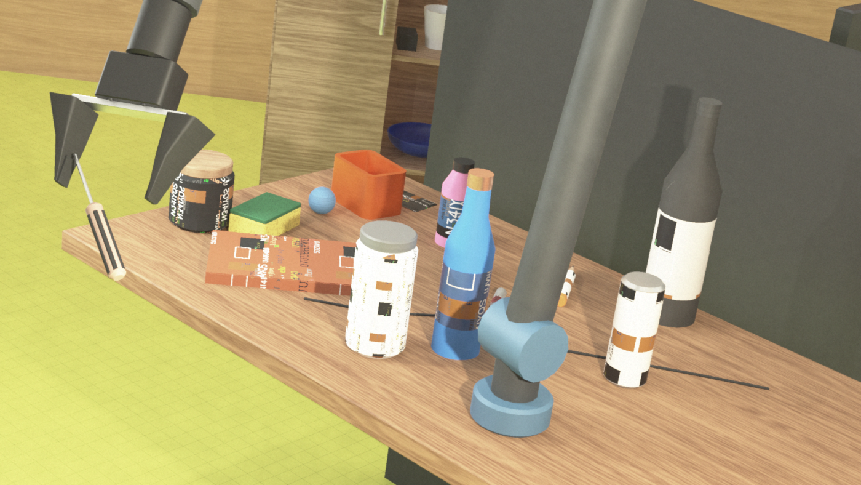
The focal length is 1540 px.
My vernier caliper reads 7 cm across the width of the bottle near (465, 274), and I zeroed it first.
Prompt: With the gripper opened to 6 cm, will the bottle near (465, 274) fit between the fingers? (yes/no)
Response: No.

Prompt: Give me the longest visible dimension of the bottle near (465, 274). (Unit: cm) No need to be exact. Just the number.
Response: 28

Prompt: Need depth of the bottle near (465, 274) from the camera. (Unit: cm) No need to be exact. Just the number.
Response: 215

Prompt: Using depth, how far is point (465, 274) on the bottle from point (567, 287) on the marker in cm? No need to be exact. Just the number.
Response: 34

